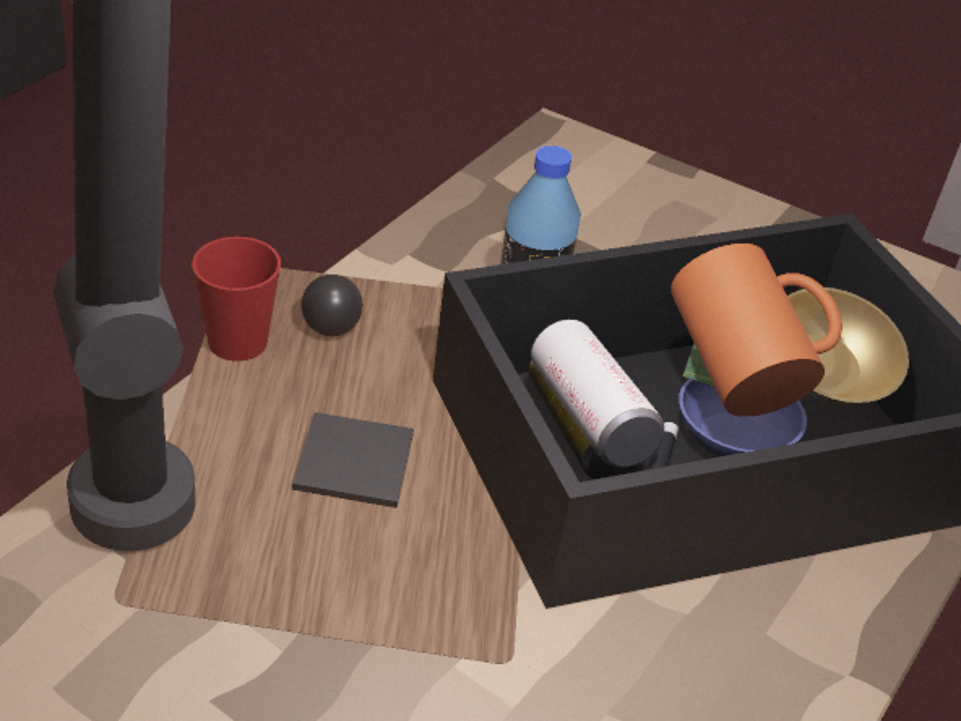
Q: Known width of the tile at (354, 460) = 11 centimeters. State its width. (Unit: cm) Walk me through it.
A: True size = 11.0 cm, as given
No estimate is needed, so the answer is 11.0 cm.
